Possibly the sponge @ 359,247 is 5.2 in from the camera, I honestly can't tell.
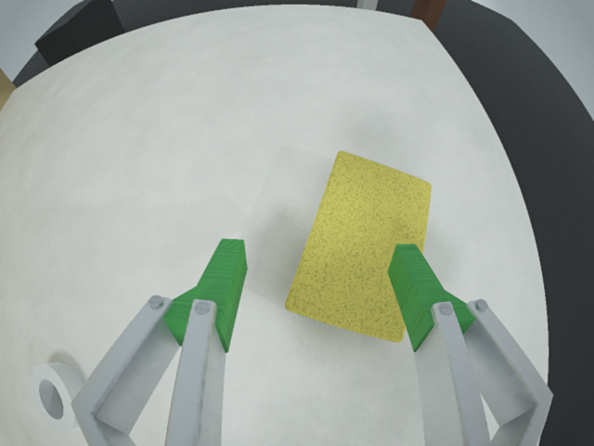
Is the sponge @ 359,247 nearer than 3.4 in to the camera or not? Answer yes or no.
no
